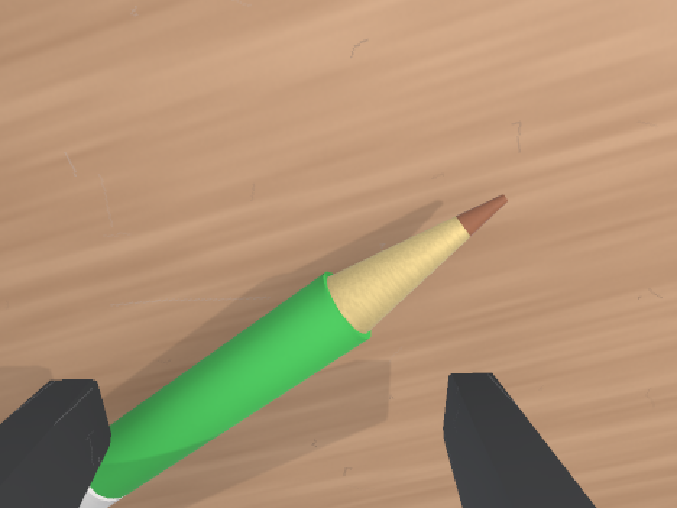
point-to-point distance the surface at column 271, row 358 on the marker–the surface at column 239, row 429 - 3.2 centimetres
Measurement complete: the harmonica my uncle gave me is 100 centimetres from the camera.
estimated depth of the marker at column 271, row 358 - 7.2 centimetres
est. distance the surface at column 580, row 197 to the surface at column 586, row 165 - 0.5 centimetres
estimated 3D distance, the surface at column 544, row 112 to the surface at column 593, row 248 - 2.6 centimetres
